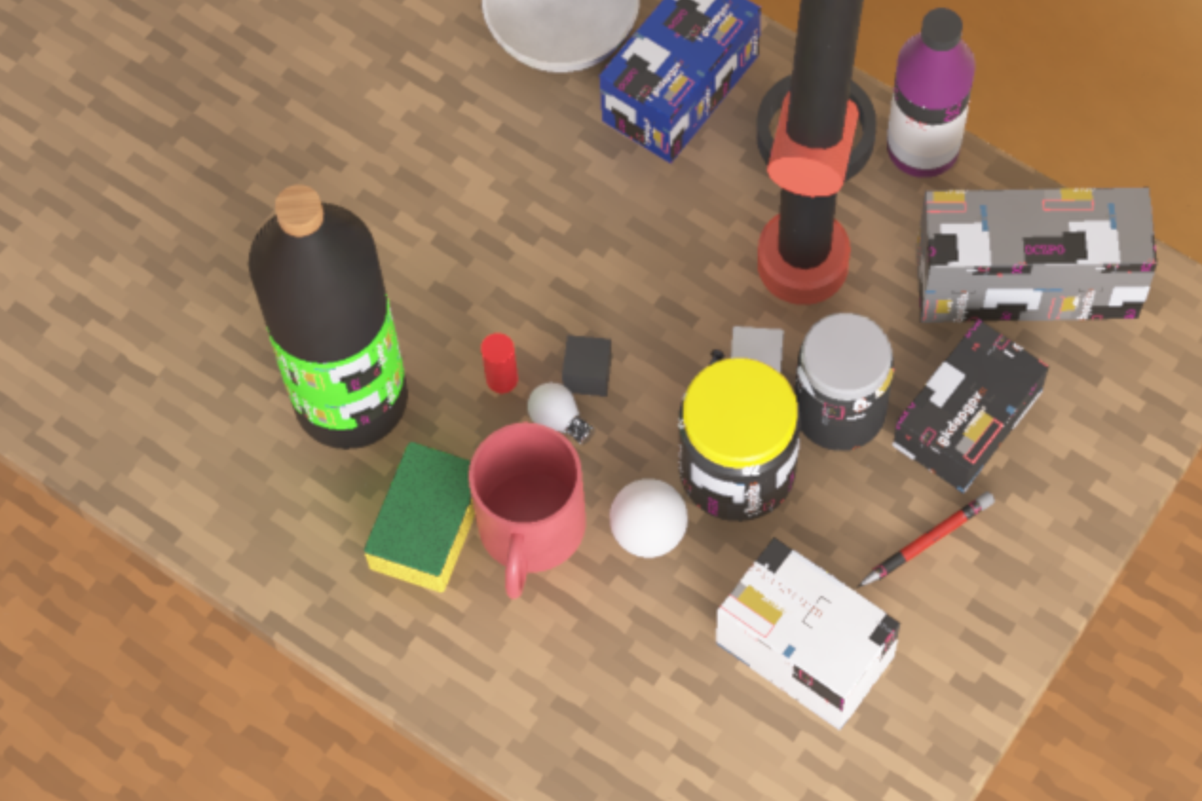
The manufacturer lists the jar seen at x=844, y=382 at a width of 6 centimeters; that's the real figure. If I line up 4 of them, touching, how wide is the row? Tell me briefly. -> That comes to 24 centimeters.
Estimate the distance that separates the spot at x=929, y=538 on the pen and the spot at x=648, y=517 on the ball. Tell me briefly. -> It comes to 19 centimeters.
